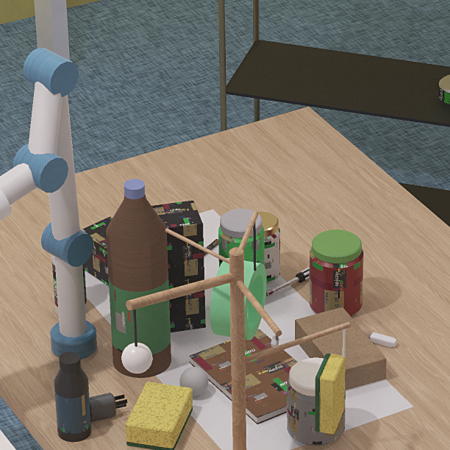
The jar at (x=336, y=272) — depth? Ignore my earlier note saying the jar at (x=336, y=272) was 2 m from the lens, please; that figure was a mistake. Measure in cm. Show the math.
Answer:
Real size ≈ 8.1 cm
Edge pixels: (310, 272), (363, 273)
Size in pixels = √((363 - 310)² + (273 - 272)²) = 53 px
Focal length ≈ 2410 px
Depth = focal length · real size / size in pixels = 2410 · 8.1 / 53 = 368.3 cm
